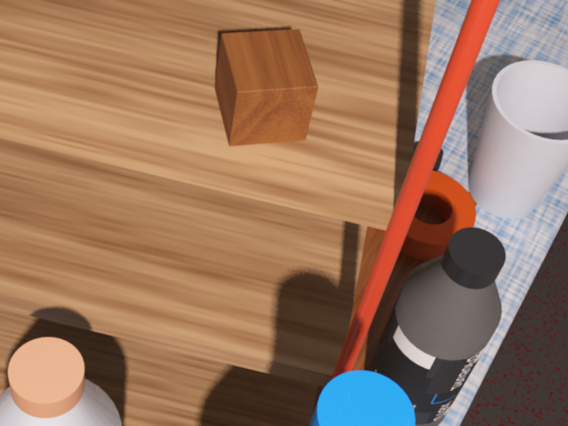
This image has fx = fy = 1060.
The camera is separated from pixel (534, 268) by 0.742 m.
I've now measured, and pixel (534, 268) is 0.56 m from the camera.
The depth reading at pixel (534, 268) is 0.56 m.
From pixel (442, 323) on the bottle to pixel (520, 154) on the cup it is 0.142 m.
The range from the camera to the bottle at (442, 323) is 0.421 m.
